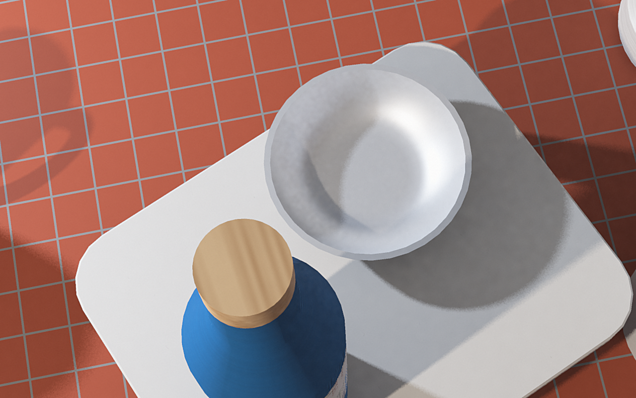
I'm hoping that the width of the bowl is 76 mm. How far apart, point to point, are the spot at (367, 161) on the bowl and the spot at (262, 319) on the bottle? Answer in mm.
254 mm
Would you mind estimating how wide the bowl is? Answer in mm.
97 mm
